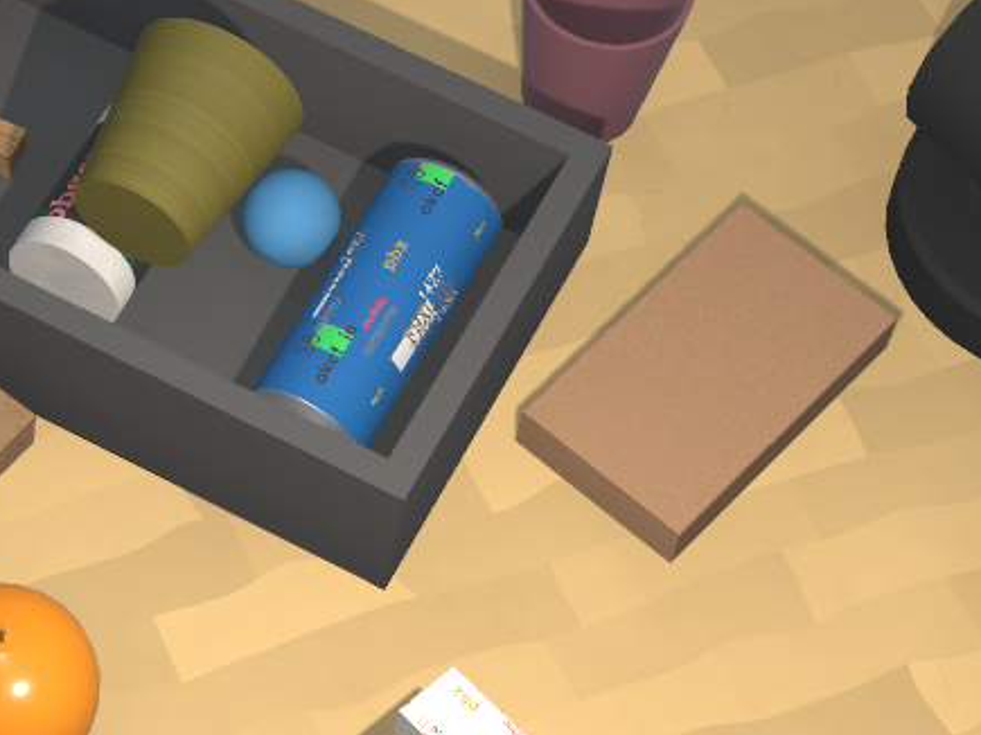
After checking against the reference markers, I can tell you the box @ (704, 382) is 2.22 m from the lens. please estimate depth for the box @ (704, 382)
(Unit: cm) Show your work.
Distance ≈ 222.0 cm, as given
No estimate is needed, so the answer is 222.0 cm.
